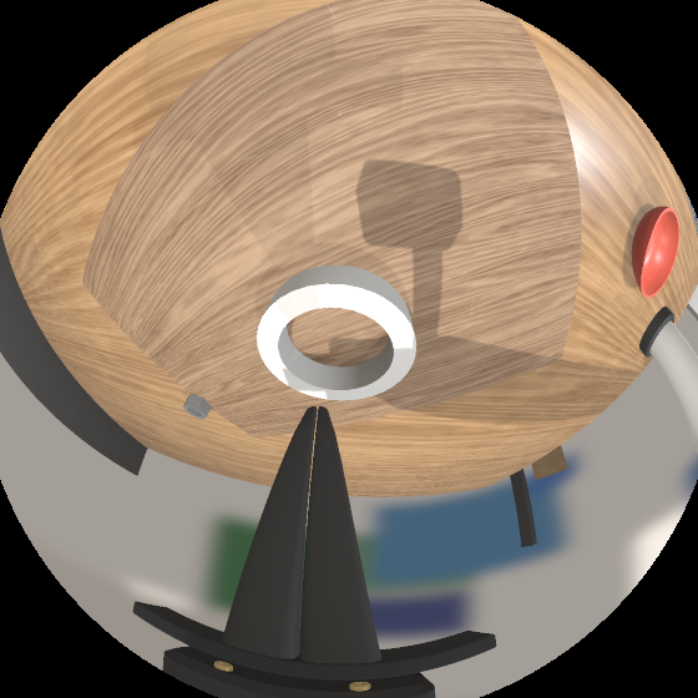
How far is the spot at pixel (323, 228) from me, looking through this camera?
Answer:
About 115 millimeters from the camera.
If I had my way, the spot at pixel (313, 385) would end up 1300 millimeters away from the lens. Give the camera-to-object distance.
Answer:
Its depth is about 174 millimeters.
